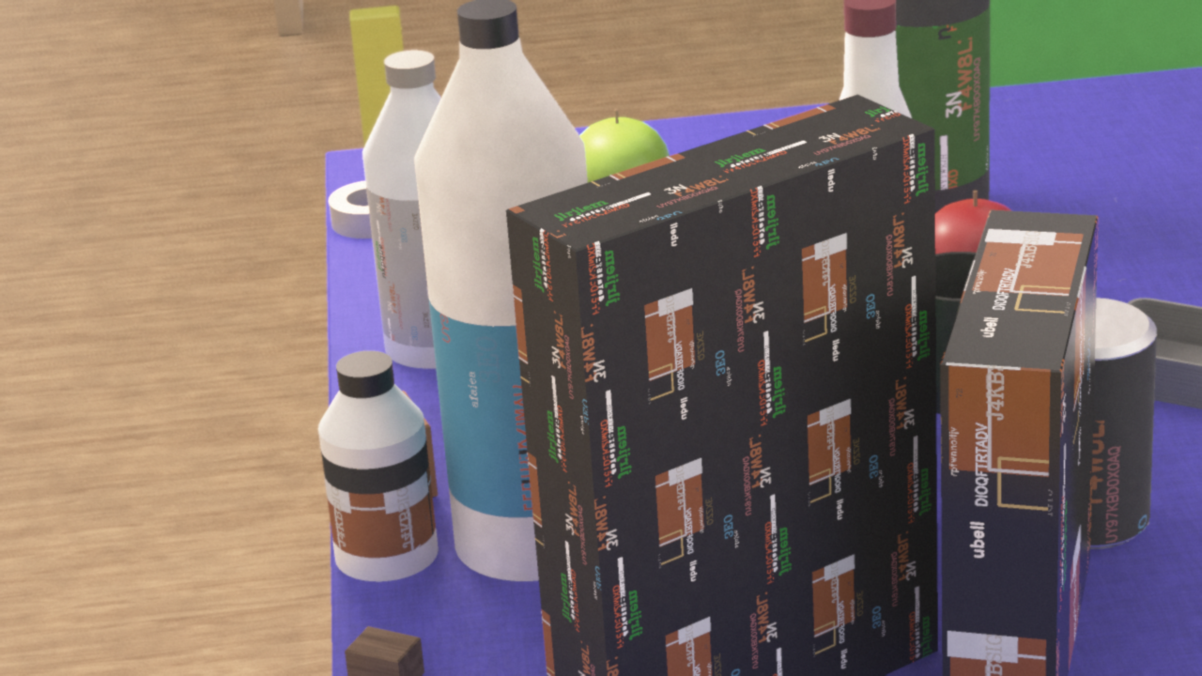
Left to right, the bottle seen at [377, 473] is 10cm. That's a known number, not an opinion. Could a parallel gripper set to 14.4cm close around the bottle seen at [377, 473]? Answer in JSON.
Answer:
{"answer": true}
